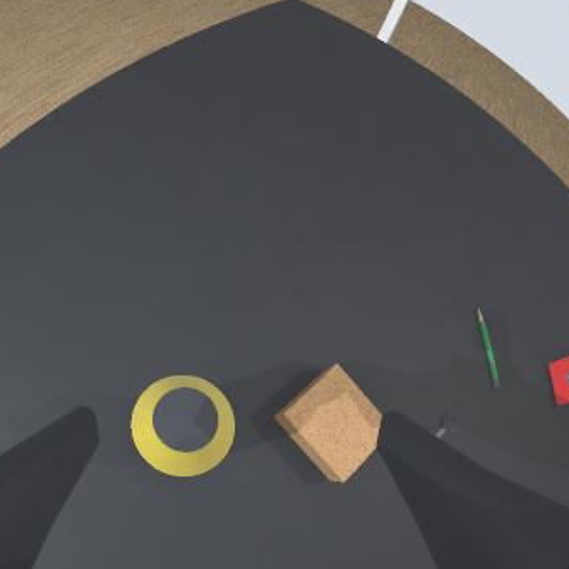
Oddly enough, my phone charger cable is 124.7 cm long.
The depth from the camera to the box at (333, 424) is 30.2 cm.
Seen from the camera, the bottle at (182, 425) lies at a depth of 15.2 cm.
